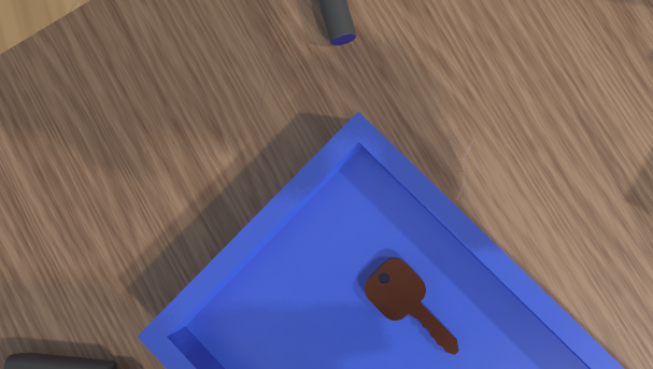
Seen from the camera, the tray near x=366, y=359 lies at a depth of 7.6 in.
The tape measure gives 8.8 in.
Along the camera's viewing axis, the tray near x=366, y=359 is 8.8 in out.
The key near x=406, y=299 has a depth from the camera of 8.6 in.
